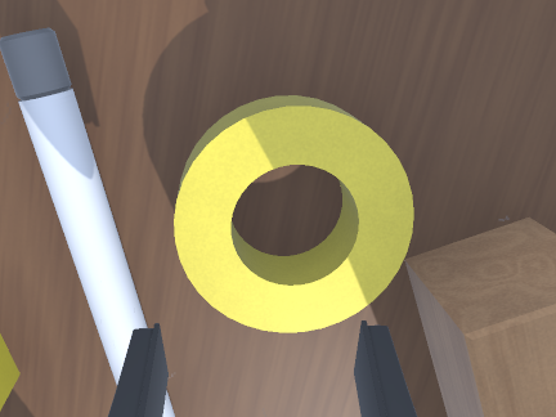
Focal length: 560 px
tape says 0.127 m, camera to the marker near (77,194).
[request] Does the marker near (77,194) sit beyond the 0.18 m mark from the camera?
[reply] no
